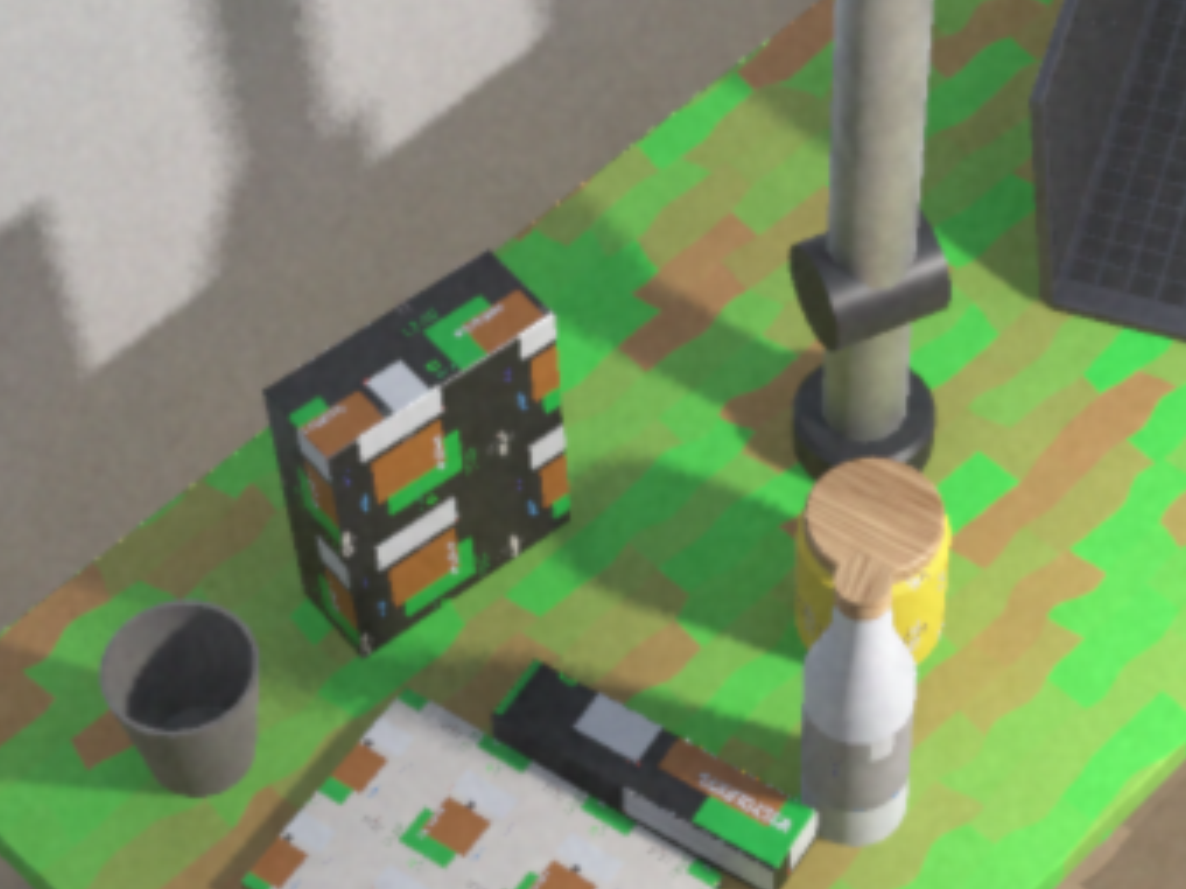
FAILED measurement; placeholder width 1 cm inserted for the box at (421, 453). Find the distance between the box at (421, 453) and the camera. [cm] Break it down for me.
Physical size ≈ 17.4 cm
Edge pixels: (294, 535), (558, 370)
Size in pixels = √((558 - 294)² + (535 - 370)²) = 311 px
Focal length ≈ 3440 px
Distance from the camera = focal length · physical size / size in pixels = 3440 · 17.4 / 311 = 192.5 cm
